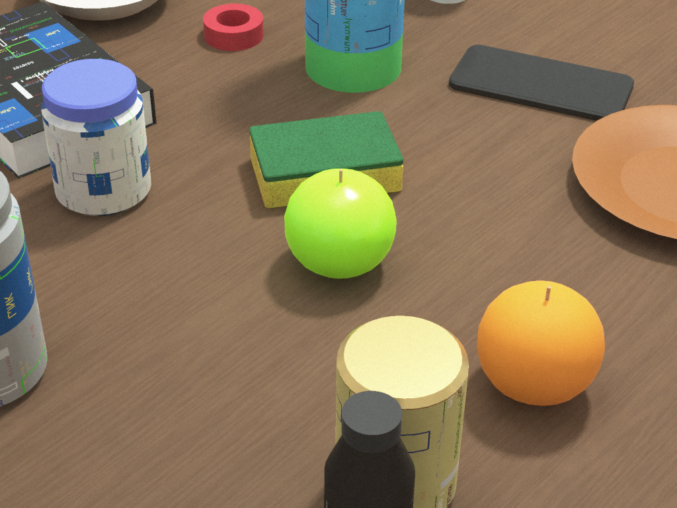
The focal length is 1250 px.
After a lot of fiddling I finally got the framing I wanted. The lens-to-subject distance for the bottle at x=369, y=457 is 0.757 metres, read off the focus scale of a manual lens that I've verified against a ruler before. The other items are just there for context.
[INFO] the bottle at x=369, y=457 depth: 0.757 metres
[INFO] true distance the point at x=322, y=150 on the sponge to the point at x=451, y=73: 0.255 metres
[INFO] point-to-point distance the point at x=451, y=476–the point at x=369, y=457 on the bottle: 0.154 metres
